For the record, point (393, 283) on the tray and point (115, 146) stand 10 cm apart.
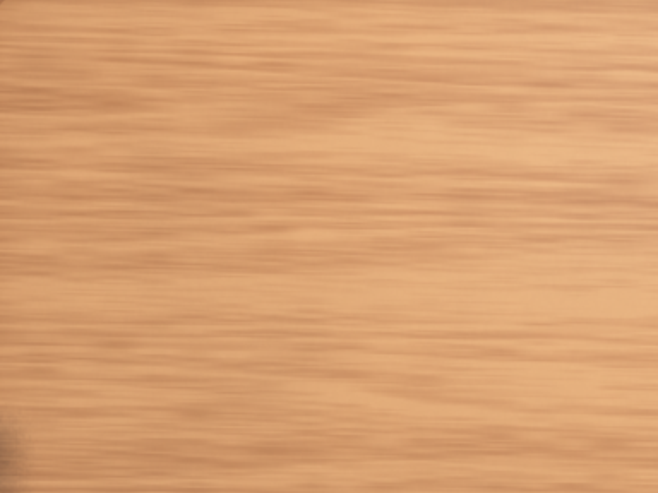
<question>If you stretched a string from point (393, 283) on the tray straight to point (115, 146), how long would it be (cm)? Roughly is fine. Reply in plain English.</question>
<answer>The 3D distance between point (393, 283) on the tray and point (115, 146) comes to 10 cm.</answer>
